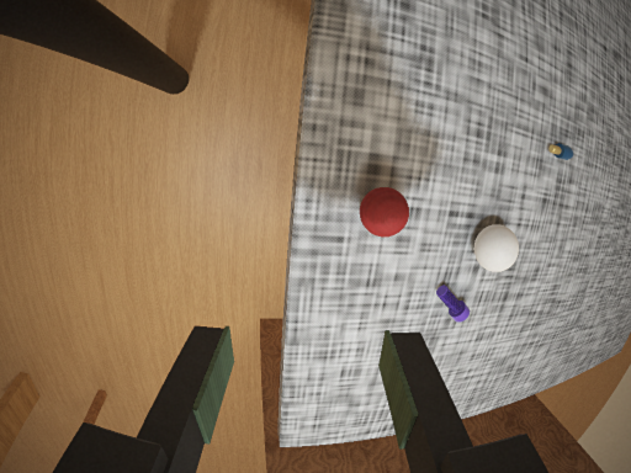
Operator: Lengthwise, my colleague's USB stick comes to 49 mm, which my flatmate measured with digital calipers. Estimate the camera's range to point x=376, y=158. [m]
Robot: 0.22 m
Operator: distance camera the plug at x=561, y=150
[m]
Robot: 0.234 m
